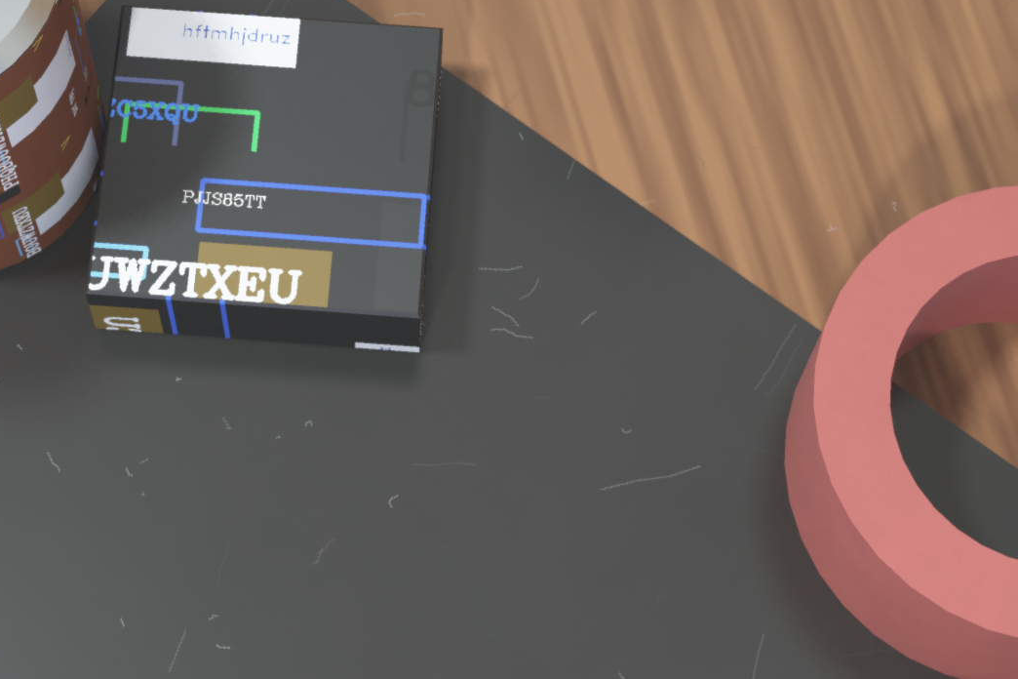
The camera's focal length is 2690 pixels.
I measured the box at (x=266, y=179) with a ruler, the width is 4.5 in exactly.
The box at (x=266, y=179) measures 4.5 in across.
